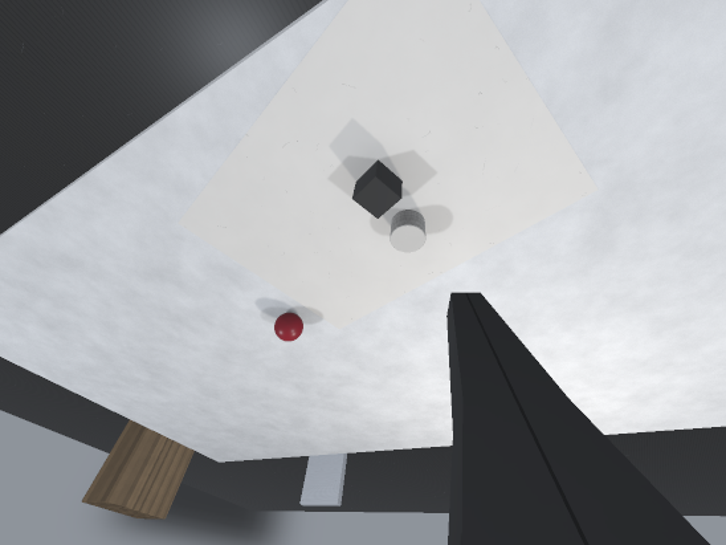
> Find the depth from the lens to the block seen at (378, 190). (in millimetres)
314
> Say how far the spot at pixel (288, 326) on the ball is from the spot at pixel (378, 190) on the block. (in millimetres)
261
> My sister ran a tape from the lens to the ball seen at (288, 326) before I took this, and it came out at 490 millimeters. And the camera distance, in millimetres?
490
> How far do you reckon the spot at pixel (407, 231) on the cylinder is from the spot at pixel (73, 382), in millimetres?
914
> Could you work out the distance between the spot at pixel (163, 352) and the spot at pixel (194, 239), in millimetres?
338
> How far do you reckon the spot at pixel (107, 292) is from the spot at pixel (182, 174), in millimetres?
301
